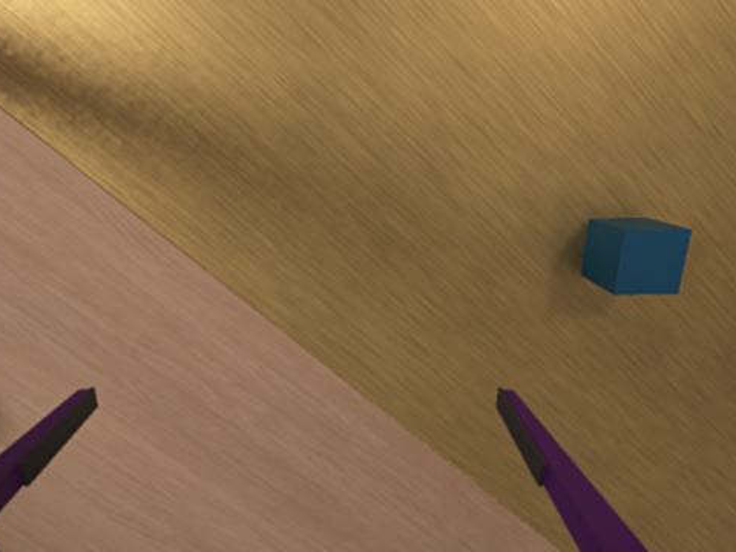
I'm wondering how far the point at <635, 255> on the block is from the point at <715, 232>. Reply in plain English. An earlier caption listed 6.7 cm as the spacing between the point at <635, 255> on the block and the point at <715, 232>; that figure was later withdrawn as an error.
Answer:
Straight line: 9.8 cm.
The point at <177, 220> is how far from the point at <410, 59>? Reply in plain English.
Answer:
roughly 19.7 cm
